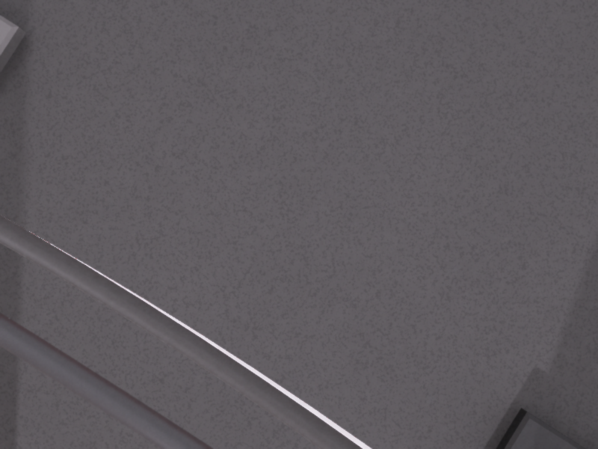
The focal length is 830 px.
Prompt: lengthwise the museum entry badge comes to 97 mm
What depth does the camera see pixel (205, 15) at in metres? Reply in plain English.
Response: In camera coordinates, pixel (205, 15) has a depth of 0.421 meters.

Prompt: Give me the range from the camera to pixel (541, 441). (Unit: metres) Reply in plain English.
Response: Pixel (541, 441) has a depth from the camera of 0.398 meters.

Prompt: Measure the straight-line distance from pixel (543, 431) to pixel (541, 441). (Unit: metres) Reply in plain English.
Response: The straight-line distance between pixel (543, 431) and pixel (541, 441) is 0.005 meters.

